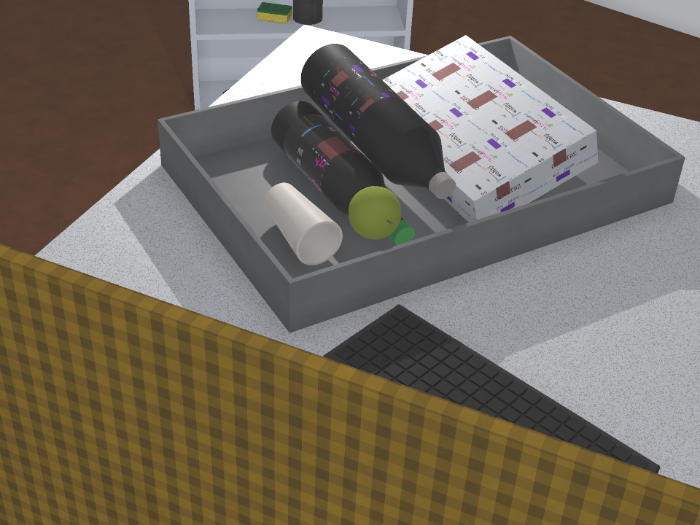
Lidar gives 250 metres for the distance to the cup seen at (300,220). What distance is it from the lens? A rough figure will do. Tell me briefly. About 1.3 metres, going by the photo. Is 250 metres a typo?
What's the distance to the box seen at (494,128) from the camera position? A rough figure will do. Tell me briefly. Approximately 1.5 metres.
